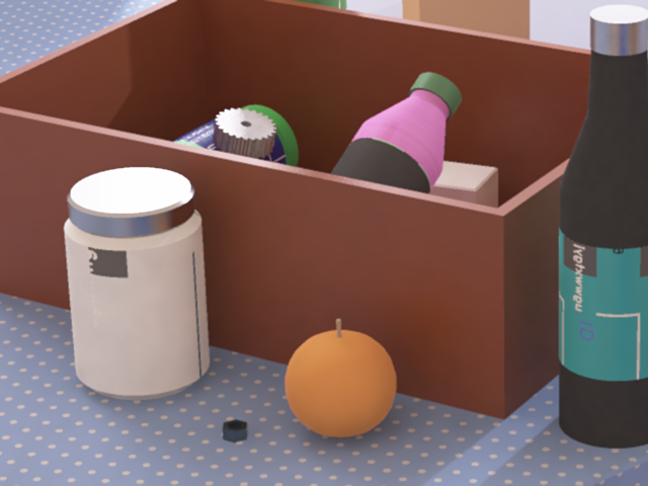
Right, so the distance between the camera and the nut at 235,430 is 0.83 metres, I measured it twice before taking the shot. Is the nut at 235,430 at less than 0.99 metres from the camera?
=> yes
